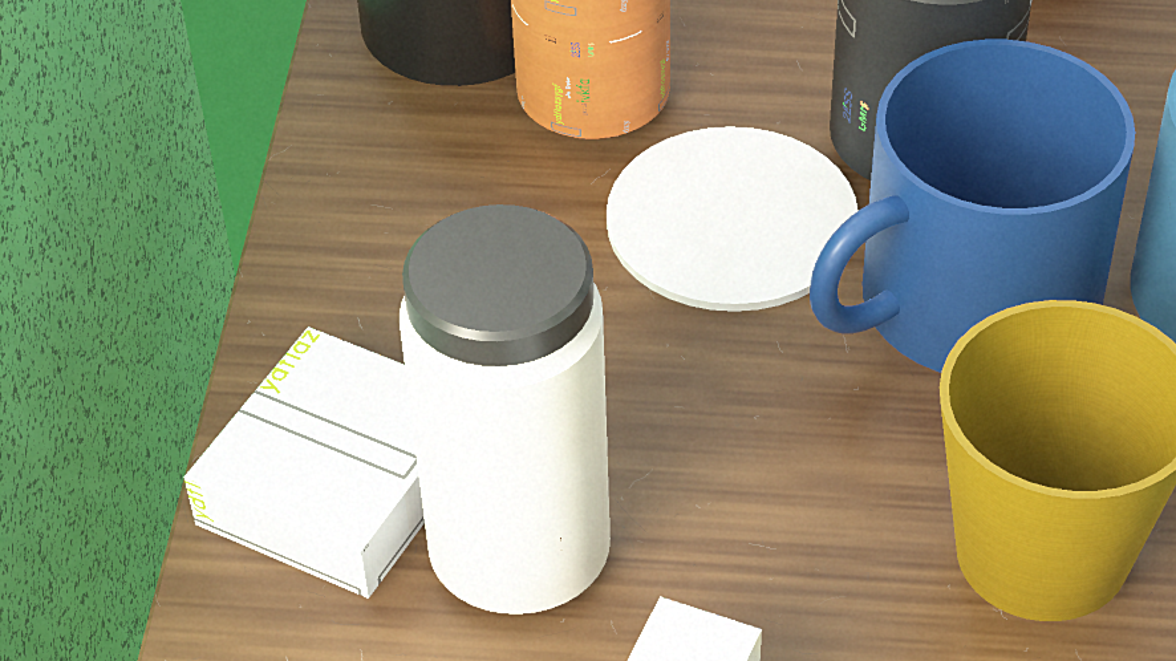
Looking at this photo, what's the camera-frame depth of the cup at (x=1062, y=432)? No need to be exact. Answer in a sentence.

It's 85cm away.

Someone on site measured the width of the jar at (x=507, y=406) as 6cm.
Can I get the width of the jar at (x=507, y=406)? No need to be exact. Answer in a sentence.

The answer is 6cm.

